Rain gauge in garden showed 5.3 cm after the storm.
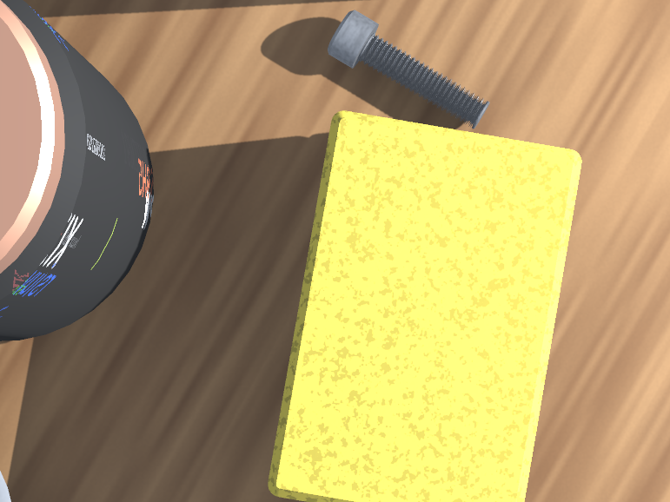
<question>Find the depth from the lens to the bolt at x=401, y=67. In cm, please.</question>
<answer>~51.2 cm</answer>
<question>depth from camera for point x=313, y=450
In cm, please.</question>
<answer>~47.6 cm</answer>
